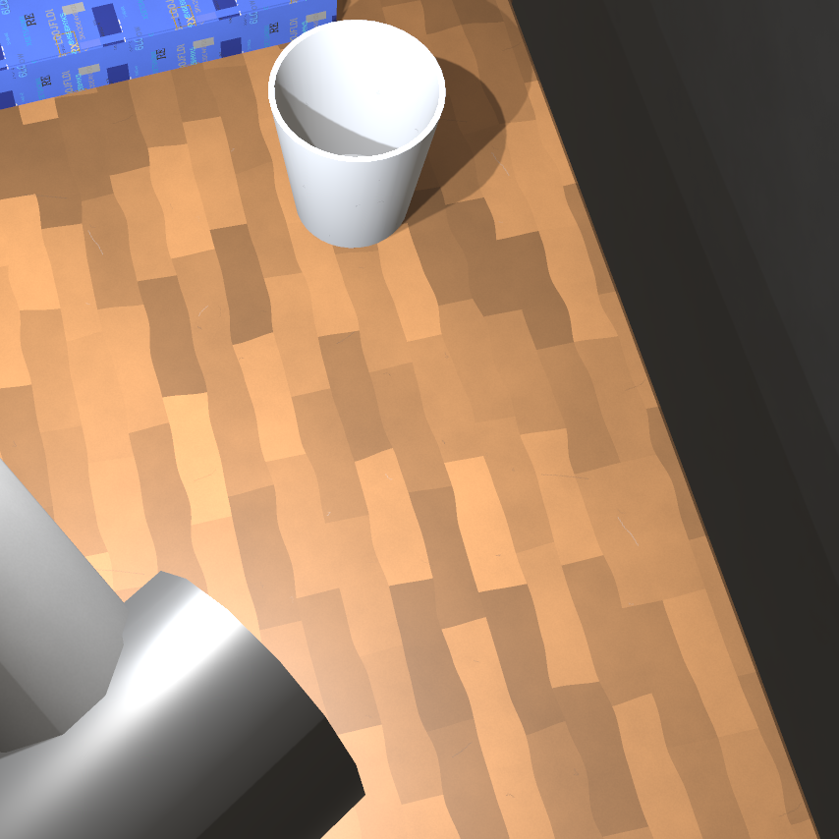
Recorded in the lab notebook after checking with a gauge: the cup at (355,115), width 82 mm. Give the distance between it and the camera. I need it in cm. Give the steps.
Real span ≈ 8.2 cm (your figure)
Endpoints: (282, 151), (441, 111)
Span in pixels = √((441 - 282)² + (151 - 111)²) = 164 px
Focal length ≈ 1740 px
Distance = focal length × real span / span in pixels = 1740 × 8.2 / 164 = 87.0 cm
